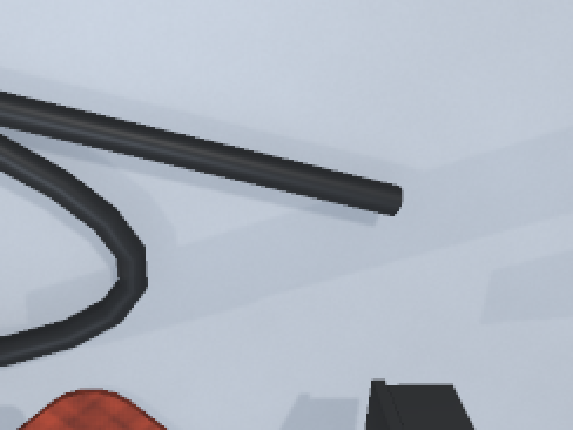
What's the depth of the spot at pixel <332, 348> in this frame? Roughly 157 mm.
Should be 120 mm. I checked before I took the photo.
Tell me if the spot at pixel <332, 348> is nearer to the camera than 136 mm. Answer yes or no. Yes.
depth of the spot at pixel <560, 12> Roughly 100 mm.
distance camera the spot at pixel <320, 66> Roughly 97 mm.
